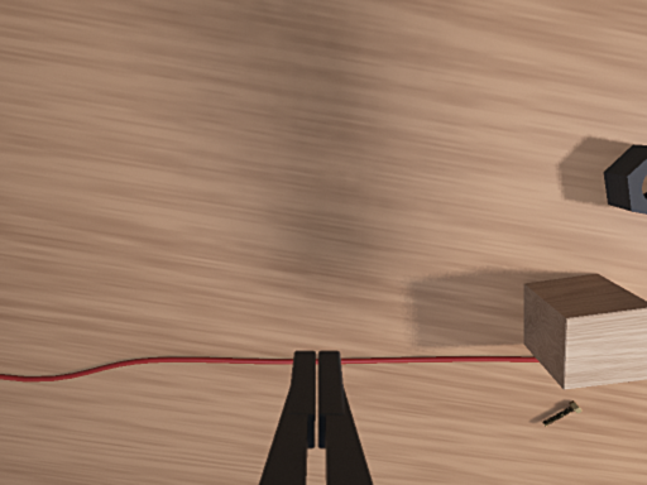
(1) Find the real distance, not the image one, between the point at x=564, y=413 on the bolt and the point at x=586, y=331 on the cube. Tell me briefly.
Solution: That's roughly 113 mm.
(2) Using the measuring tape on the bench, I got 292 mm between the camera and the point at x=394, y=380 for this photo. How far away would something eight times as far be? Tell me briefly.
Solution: Going by the figure you gave, it's 2336 mm.
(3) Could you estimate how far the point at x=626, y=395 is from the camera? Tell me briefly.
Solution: It's 293 mm away.
